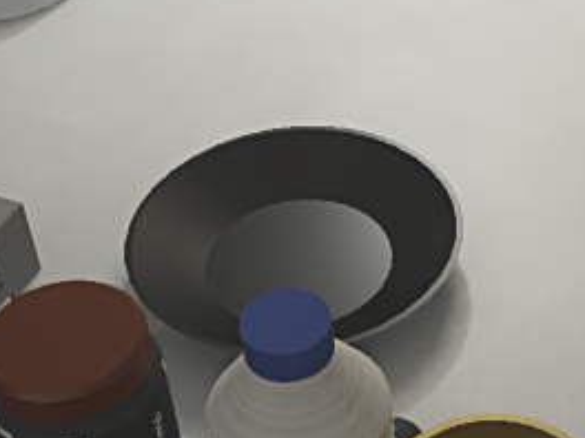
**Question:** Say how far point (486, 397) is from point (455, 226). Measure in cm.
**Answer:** I get 8.6 cm.

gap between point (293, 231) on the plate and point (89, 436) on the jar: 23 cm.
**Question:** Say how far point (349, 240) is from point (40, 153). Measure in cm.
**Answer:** Straight line: 17.4 cm.

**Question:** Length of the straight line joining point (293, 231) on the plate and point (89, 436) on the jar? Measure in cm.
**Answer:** No need to estimate: it's 23 cm.

